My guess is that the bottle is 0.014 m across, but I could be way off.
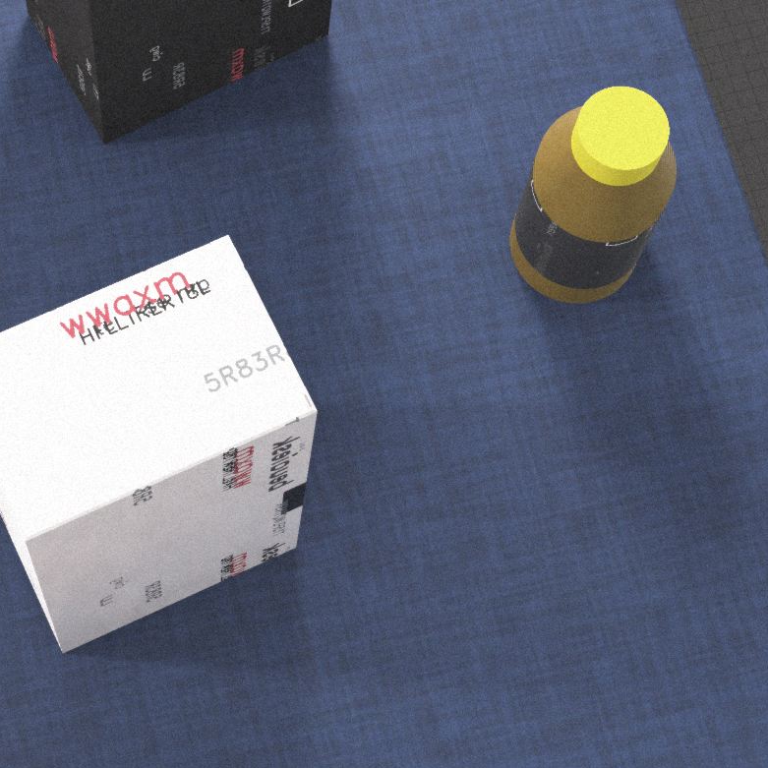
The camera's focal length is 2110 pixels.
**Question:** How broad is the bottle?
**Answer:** 0.046 m

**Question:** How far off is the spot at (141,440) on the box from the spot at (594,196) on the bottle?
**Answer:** 0.2 m

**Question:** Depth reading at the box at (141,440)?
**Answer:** 0.595 m

